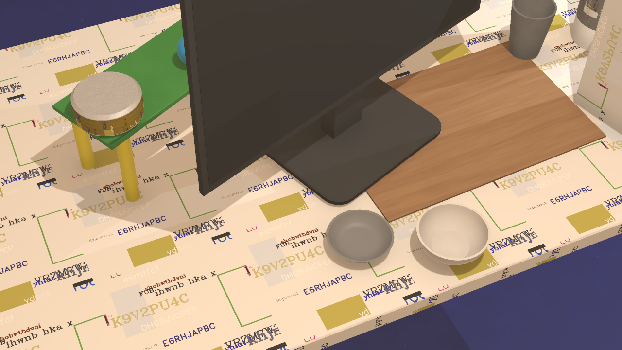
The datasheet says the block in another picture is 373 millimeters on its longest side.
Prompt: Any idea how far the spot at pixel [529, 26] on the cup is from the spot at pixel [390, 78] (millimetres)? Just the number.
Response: 214

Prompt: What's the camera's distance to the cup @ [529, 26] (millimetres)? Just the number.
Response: 1376

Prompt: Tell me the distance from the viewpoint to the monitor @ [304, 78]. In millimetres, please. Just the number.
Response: 1144

